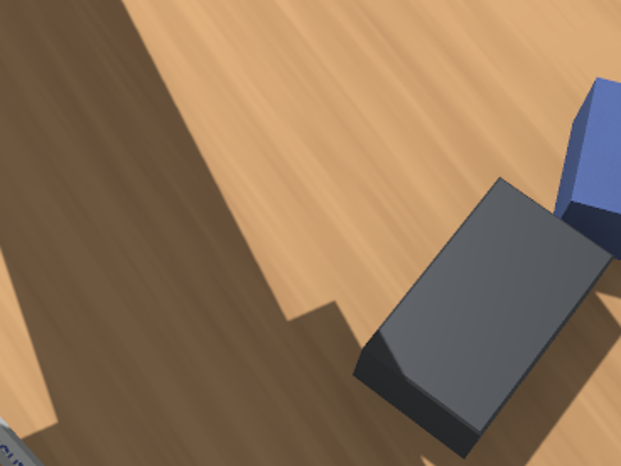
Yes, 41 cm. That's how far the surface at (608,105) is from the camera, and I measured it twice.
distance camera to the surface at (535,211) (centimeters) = 40
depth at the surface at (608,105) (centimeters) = 41
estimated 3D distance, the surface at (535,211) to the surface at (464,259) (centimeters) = 2
